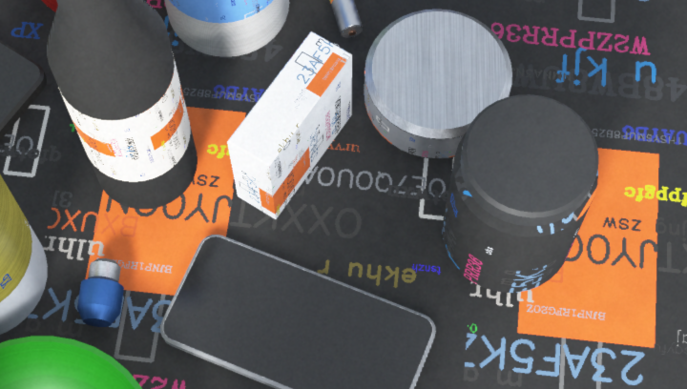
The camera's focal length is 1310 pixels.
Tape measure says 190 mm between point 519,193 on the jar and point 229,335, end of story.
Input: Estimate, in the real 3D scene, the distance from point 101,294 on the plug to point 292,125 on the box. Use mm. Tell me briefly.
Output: Straight line: 143 mm.
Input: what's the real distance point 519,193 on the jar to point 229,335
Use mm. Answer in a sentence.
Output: I get 190 mm.
